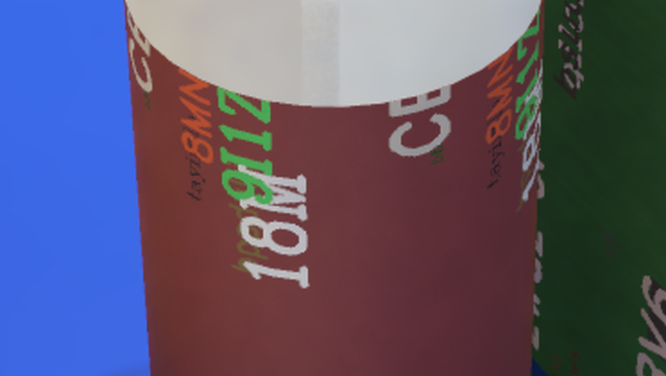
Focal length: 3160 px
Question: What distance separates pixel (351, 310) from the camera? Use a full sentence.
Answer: Relative to the camera, pixel (351, 310) sits at a depth of 51.8 centimeters.

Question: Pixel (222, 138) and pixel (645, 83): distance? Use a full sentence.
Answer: From pixel (222, 138) to pixel (645, 83) it is 8.9 centimeters.

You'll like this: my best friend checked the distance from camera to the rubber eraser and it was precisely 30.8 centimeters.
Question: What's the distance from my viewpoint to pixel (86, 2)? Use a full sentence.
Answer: Pixel (86, 2) is at a depth of 72.4 centimeters.

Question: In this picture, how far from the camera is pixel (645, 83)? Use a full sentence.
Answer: In camera coordinates, pixel (645, 83) has a depth of 55.1 centimeters.

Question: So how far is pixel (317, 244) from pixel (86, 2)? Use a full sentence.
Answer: Measured point to point, pixel (317, 244) and pixel (86, 2) are 22.8 centimeters apart.

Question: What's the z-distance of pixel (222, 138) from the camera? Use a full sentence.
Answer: The camera depth at pixel (222, 138) is 50 centimeters.

